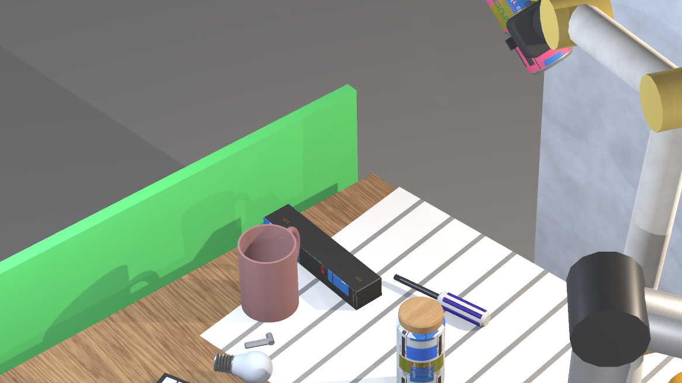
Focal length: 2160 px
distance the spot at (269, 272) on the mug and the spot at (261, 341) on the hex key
about 0.1 meters
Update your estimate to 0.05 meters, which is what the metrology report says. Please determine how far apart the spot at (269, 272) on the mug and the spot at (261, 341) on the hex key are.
0.05 meters
